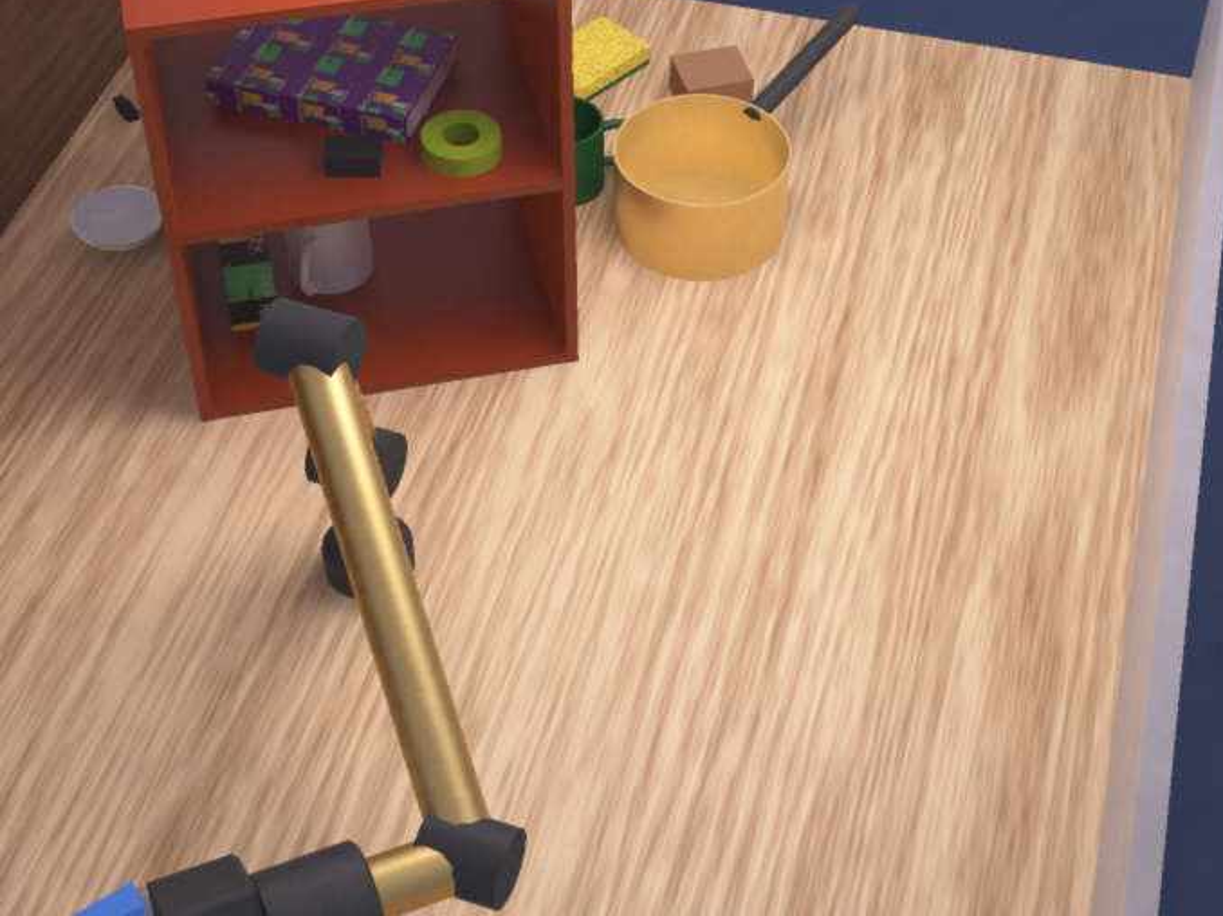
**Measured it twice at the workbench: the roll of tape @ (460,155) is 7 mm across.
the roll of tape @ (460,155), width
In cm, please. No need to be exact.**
It looks closer to 7 centimeters, so I'd double-check that 7 mm.

